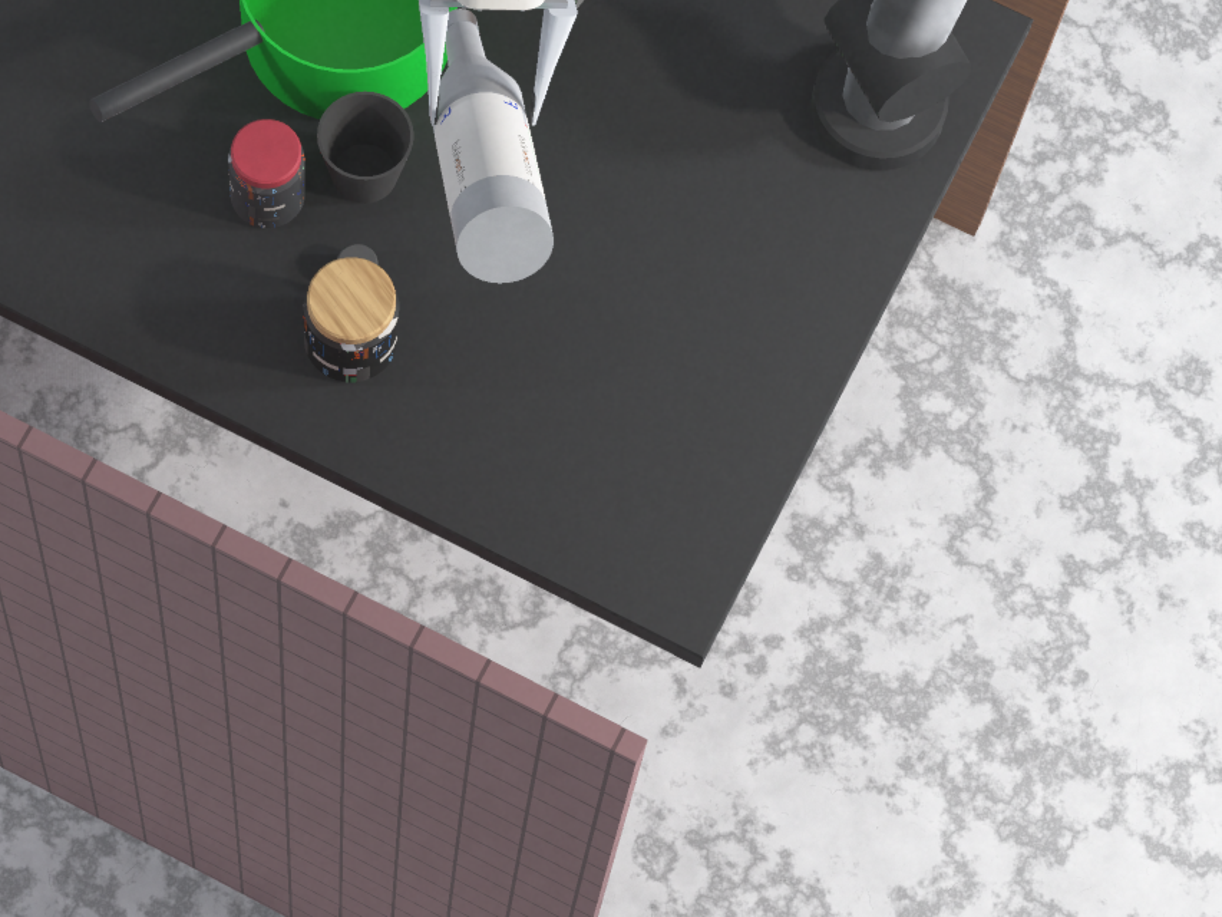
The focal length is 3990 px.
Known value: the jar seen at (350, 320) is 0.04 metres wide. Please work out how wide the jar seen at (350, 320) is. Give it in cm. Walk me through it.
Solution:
Actual size: about 4.0 cm, as given
So the width is 4.0 cm.
